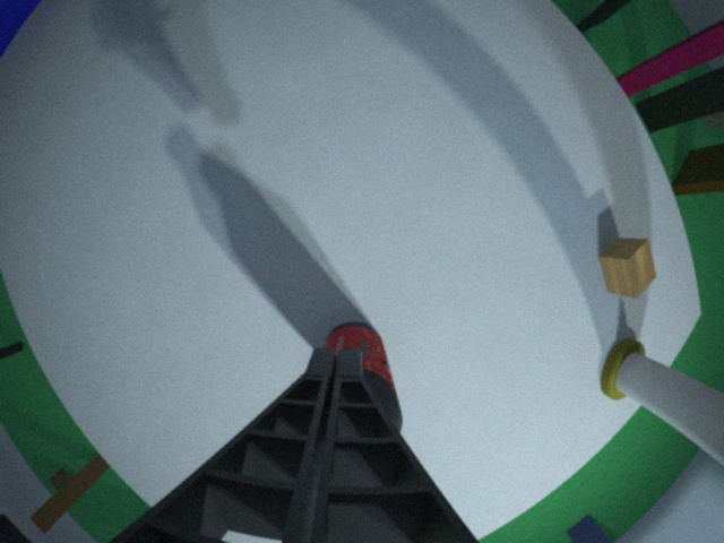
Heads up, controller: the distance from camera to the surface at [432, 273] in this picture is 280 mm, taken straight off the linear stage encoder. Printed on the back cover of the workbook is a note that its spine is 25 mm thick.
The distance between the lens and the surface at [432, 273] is 280 mm.
